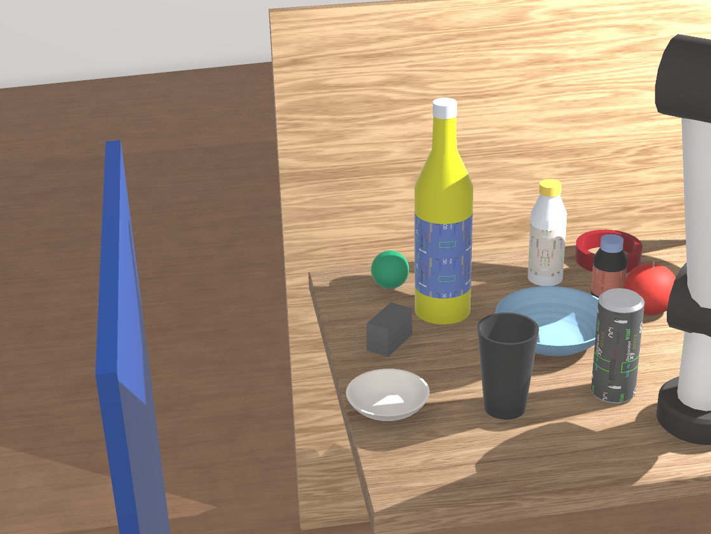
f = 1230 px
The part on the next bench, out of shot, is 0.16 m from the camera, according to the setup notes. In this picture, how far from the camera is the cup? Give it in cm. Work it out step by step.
Physical span ≈ 12.5 cm
Edge pixels: (508, 312), (508, 419)
Span in the image = 419 − 312 = 107 px
Depth = focal length × physical span / span in the image = 1230 × 12.5 / 107 = 143.7 cm
